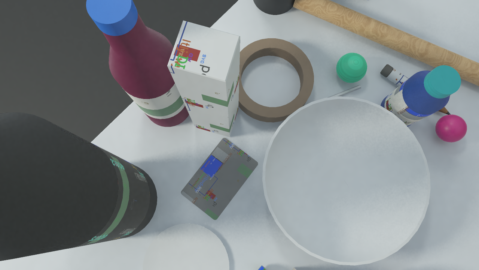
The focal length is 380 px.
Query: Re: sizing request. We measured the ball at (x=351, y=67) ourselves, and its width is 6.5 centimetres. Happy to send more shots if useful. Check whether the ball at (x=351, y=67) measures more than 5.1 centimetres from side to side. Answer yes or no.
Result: yes
